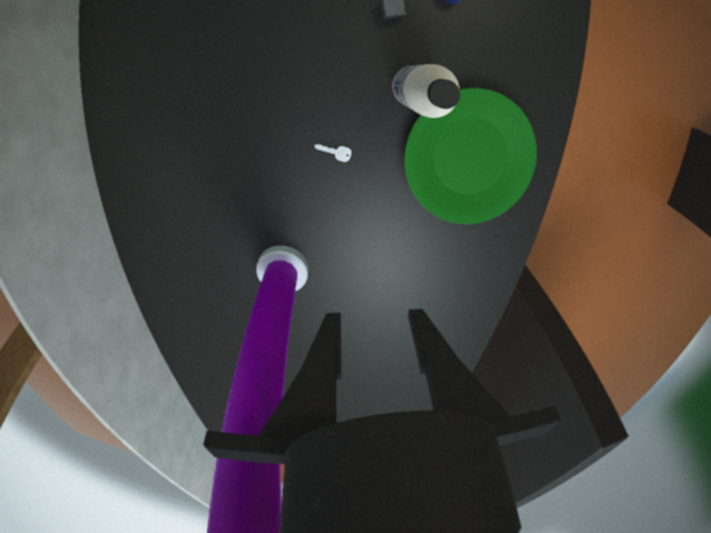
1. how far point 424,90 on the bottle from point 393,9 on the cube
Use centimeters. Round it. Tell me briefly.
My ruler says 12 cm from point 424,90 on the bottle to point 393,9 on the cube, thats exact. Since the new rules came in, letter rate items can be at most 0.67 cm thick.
You said it's 12 cm.
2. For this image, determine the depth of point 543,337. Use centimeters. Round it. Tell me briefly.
That's 78 cm.
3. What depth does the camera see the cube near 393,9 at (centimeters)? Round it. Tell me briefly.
It's 24 cm away.
